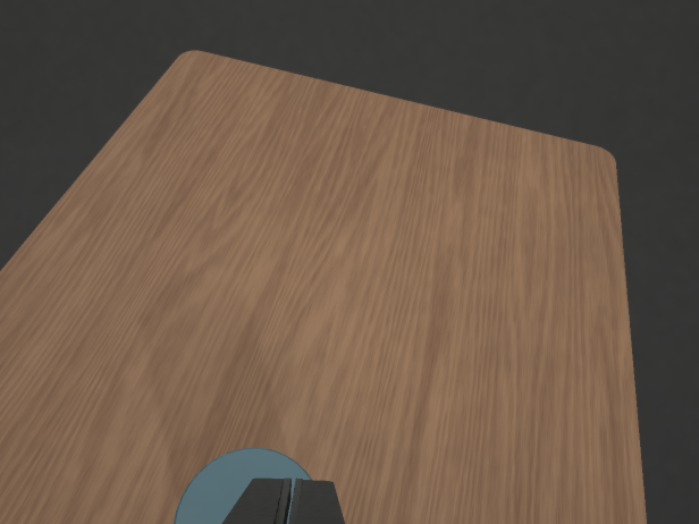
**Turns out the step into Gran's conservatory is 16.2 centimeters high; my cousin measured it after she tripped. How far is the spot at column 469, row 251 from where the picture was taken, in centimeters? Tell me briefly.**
About 31.8 centimeters from the camera.

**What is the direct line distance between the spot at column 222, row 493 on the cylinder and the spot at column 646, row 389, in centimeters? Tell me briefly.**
approx 21 centimeters

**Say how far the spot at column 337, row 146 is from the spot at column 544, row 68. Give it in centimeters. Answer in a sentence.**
That's roughly 19.9 centimeters.

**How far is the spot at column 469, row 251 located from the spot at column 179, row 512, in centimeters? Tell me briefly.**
Around 20.6 centimeters.

